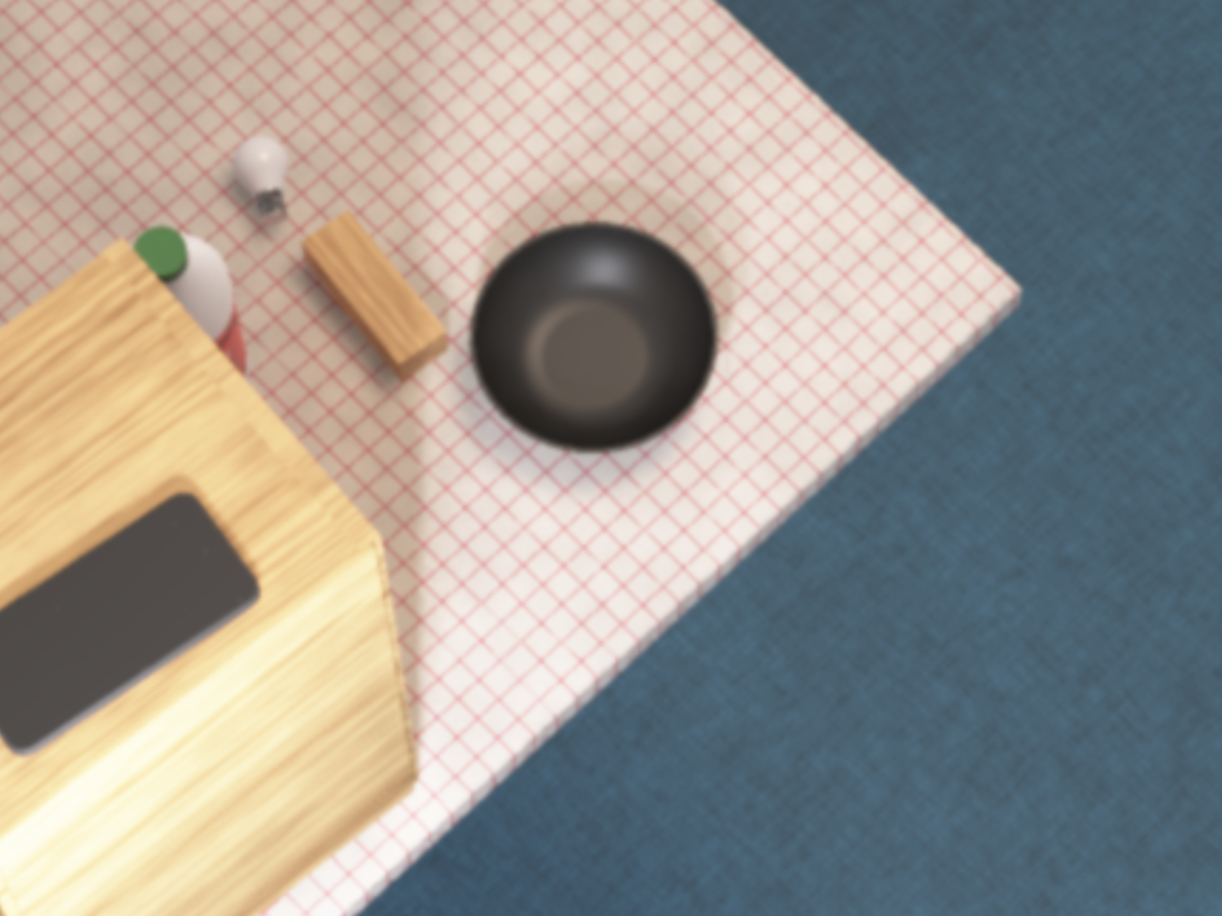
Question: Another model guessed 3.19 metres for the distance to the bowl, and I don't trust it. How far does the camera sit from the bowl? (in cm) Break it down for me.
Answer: Real size ≈ 14.8 cm
Opposite edges: (469, 337), (718, 337)
Size in pixels = 718 − 469 = 249 px
Focal length ≈ 4680 px
Depth = focal length × real size / size in pixels = 4680 × 14.8 / 249 = 278.2 cm
